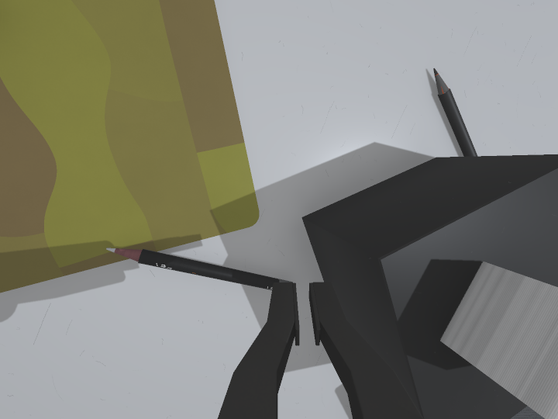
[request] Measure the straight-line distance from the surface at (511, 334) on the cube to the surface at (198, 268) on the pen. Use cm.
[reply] 17.7 cm.
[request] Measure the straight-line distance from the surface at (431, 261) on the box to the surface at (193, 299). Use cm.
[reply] 16.4 cm.
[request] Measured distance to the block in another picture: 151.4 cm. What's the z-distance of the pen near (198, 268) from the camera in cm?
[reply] 18.9 cm.
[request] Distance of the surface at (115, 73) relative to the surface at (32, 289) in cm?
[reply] 14.9 cm.
